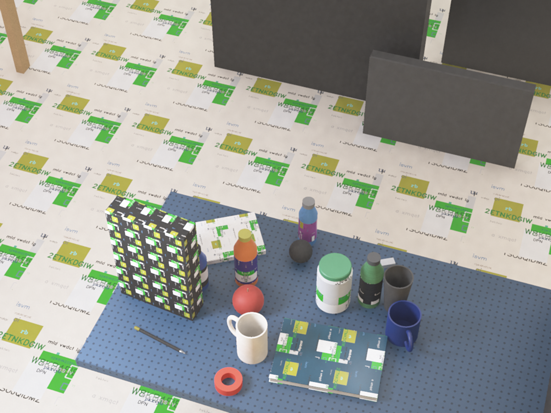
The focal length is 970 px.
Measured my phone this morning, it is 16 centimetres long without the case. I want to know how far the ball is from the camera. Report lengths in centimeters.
229

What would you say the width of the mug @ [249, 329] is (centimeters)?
7

